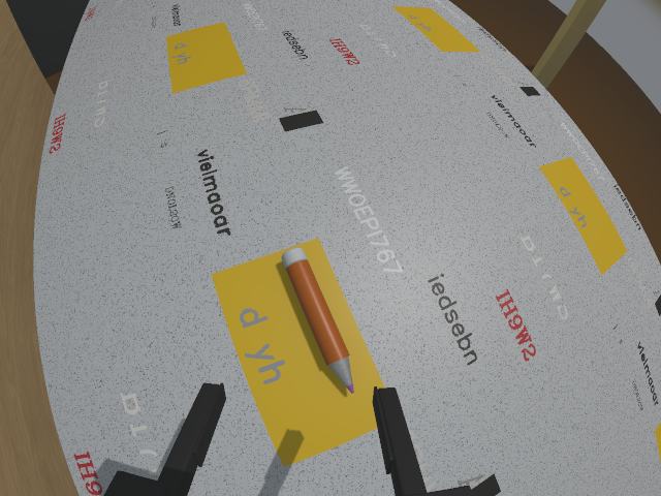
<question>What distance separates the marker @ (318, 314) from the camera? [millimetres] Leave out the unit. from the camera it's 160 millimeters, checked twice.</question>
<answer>160</answer>
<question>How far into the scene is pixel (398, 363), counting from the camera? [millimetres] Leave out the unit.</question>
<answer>167</answer>
